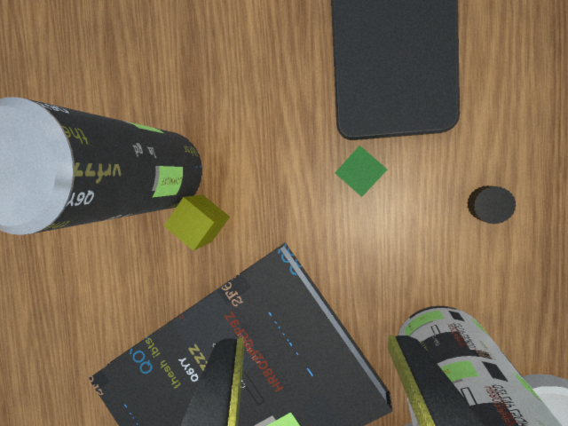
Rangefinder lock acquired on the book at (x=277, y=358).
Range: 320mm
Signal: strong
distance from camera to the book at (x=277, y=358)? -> 320mm
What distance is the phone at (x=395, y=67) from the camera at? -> 299mm
